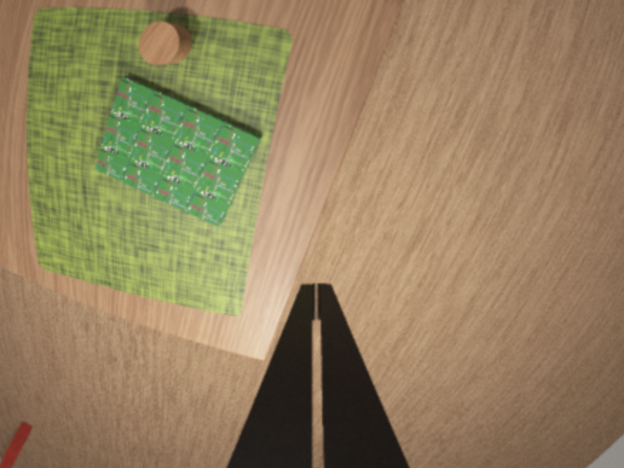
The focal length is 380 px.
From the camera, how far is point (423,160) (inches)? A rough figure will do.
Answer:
53 in
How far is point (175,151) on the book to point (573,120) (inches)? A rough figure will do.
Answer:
62 in
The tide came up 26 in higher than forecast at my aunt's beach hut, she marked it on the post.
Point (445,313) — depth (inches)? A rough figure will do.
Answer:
67 in
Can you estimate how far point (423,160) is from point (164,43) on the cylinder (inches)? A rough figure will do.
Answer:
46 in
